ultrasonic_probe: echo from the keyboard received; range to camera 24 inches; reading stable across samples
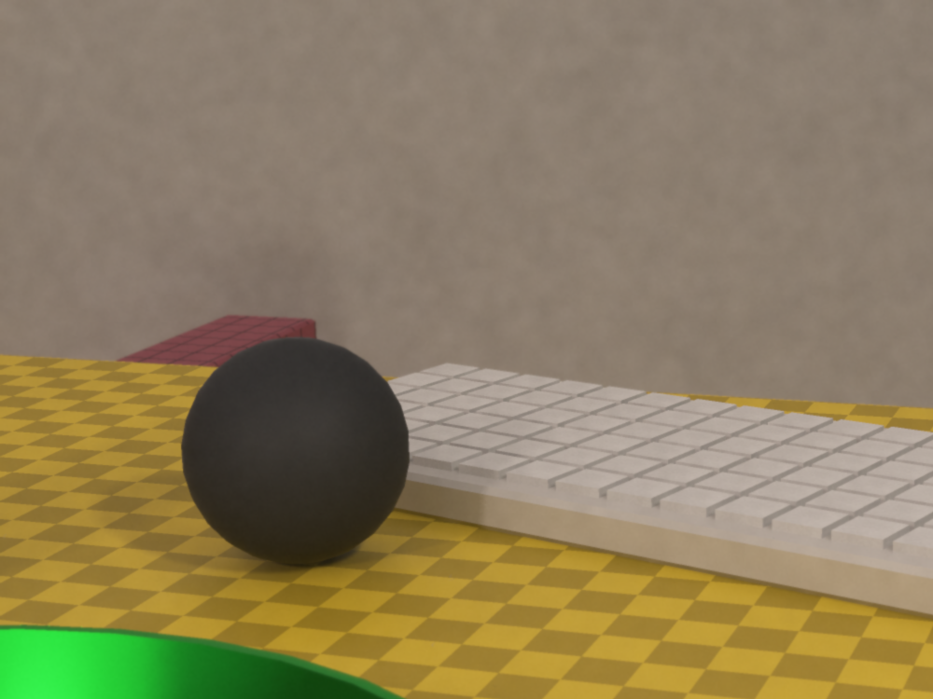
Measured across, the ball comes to 2.6 inches.
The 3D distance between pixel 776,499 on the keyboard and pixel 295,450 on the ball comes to 5.7 inches.
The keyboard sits 24 inches from the camera.
